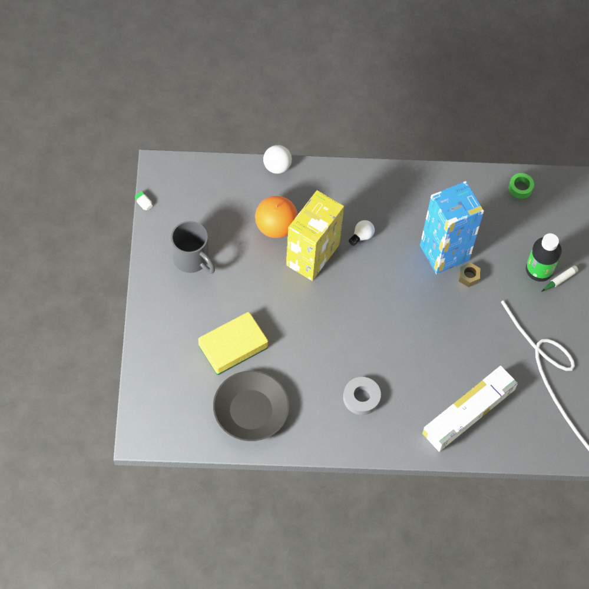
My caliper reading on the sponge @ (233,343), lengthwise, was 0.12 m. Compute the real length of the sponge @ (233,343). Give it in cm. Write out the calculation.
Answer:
Physical size = 12.0 cm, as given
No estimate is needed, so the answer is 12.0 cm.
